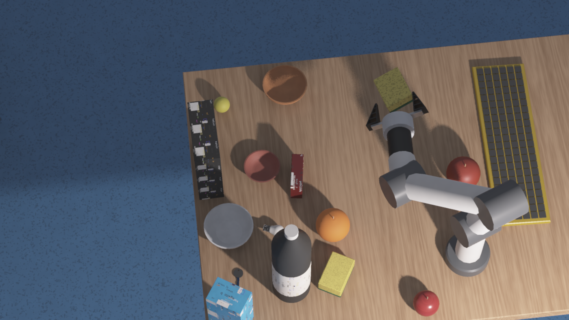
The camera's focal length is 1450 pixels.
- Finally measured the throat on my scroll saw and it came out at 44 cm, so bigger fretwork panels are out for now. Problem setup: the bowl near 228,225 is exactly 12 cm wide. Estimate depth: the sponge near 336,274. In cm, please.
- around 348 cm
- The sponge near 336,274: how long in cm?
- around 10 cm
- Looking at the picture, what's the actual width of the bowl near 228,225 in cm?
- 12 cm
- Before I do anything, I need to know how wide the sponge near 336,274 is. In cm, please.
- around 6 cm
